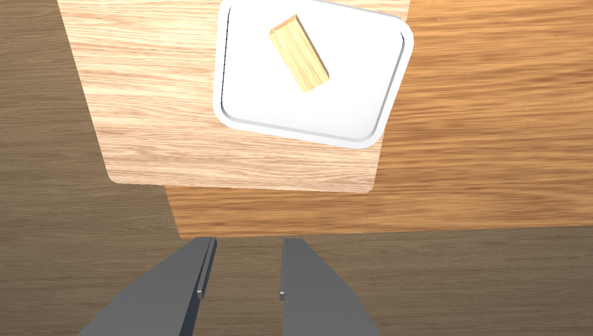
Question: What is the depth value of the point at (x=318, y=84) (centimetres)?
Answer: 31.7

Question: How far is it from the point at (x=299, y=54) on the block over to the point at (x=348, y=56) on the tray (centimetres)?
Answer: 4.7

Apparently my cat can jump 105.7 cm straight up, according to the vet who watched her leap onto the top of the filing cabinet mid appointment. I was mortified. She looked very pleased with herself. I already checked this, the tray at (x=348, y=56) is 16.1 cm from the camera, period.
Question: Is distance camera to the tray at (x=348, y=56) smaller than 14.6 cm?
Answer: No

